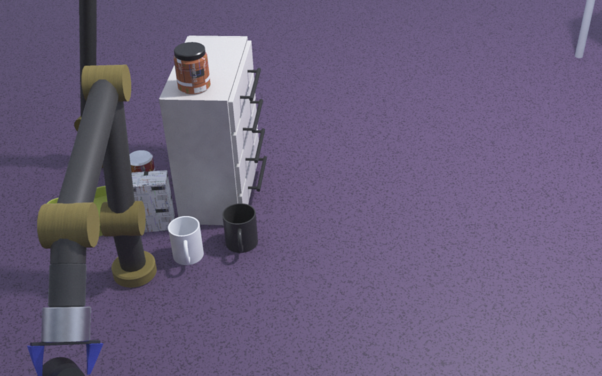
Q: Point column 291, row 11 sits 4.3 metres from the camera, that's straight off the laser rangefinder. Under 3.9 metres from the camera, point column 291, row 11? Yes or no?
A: No.
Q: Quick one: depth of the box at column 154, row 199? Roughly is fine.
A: It's 2.7 metres away.
